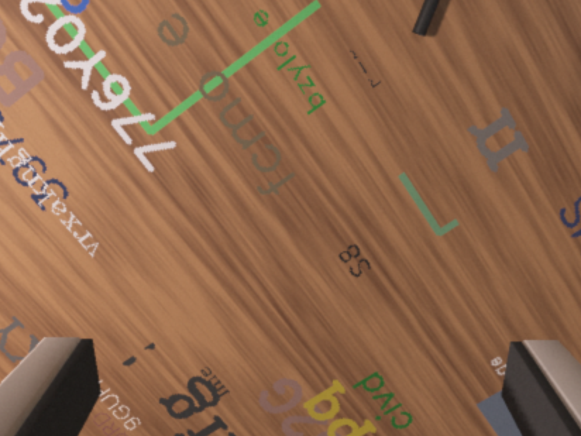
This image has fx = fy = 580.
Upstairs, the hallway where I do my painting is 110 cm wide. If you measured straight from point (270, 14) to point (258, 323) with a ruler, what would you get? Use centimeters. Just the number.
15.9
